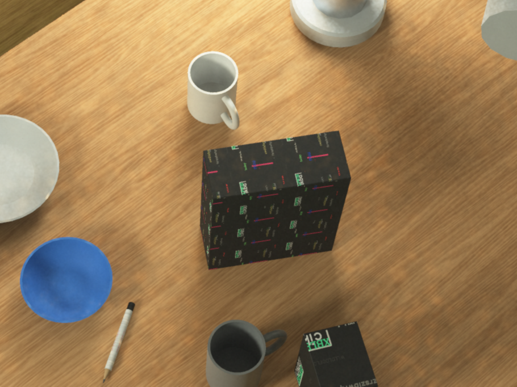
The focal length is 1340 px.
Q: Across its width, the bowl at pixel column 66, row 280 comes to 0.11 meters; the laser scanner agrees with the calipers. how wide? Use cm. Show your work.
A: True size = 11.0 cm (your figure)
So the width is 11.0 cm.
